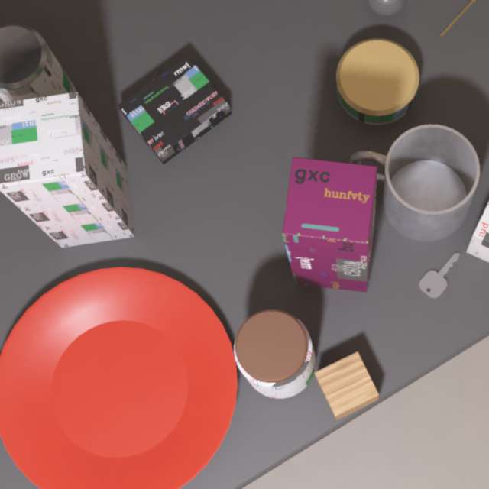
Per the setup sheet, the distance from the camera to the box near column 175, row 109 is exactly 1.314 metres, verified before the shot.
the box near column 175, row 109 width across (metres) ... 0.106
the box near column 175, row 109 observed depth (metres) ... 1.314
